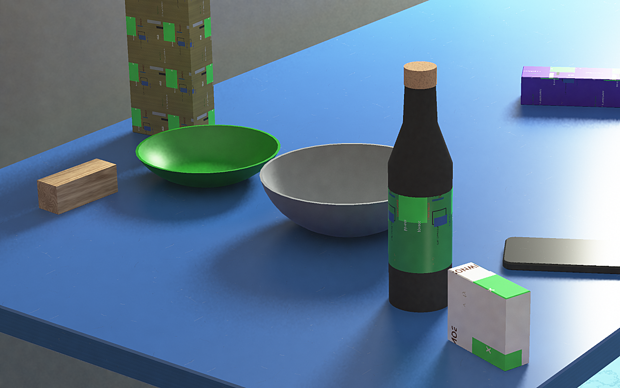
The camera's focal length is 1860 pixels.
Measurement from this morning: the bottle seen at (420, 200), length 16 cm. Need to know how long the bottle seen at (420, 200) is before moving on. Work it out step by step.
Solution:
Real size ≈ 16.0 cm, as given
There's nothing to calculate: the length is 16.0 cm.
